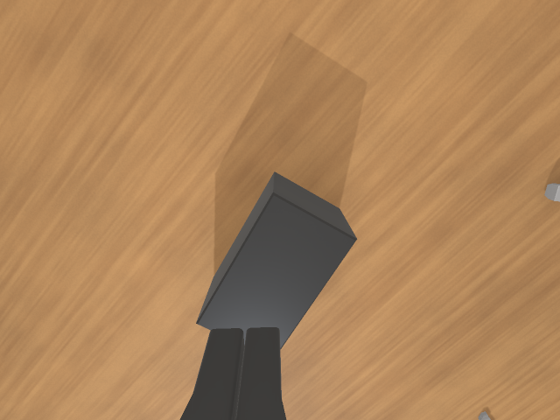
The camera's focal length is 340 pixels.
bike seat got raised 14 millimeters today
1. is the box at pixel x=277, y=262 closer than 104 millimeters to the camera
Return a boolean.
False
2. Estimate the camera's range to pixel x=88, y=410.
217 millimeters.
